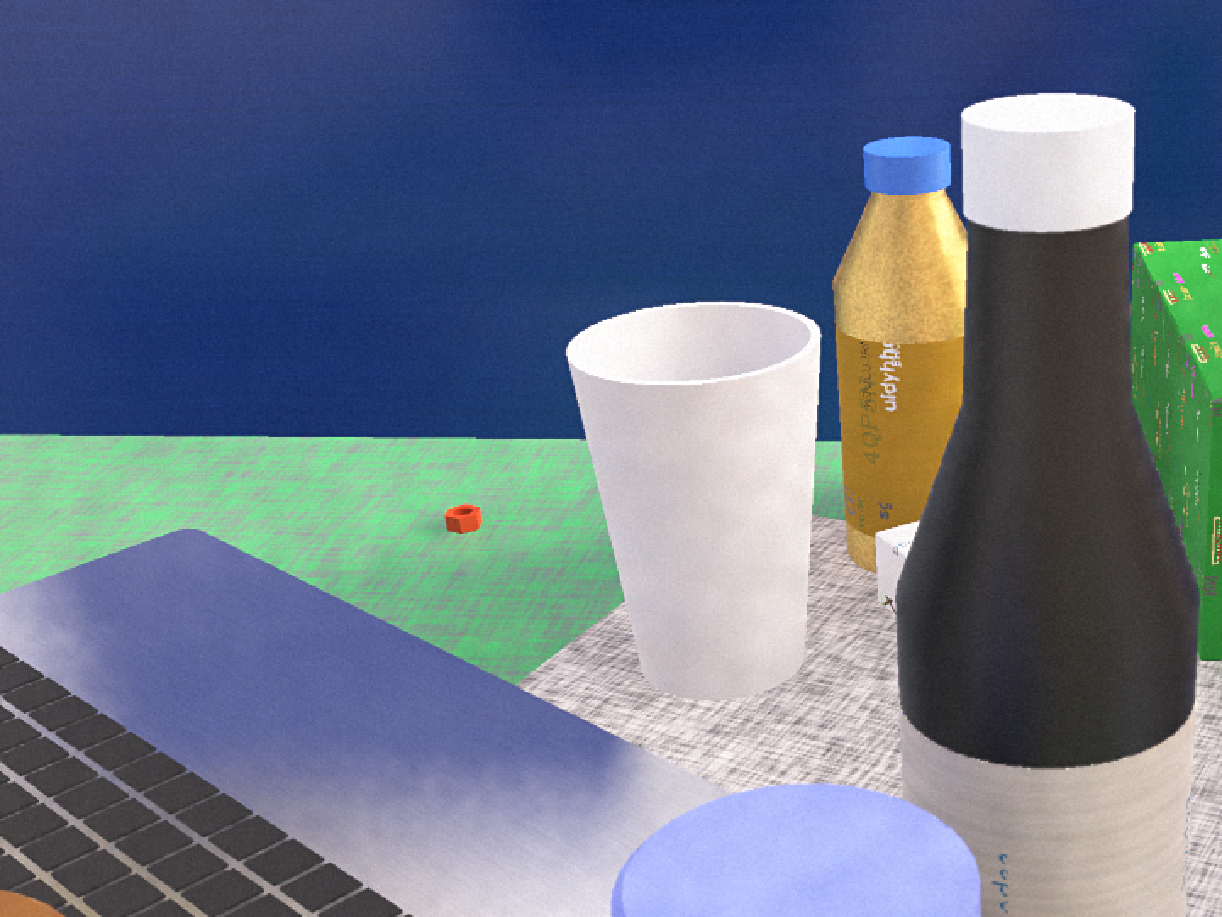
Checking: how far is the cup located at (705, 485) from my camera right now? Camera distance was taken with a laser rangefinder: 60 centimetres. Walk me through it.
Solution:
Distance = 60.0 cm, as given
So the depth is 60.0 cm.
